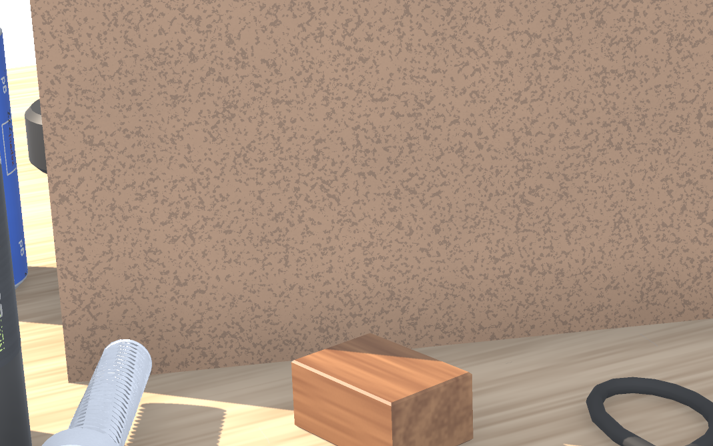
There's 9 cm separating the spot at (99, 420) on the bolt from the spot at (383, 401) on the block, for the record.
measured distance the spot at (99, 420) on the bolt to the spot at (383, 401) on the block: 9 cm
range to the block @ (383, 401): 50 cm
